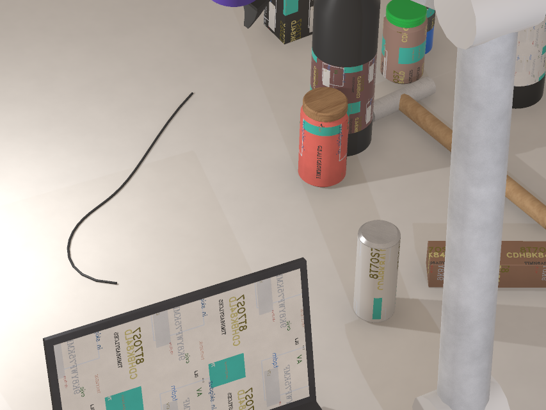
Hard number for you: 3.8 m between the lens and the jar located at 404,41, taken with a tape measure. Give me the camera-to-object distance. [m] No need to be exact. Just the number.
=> 3.8
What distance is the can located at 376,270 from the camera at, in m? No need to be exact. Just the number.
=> 3.4
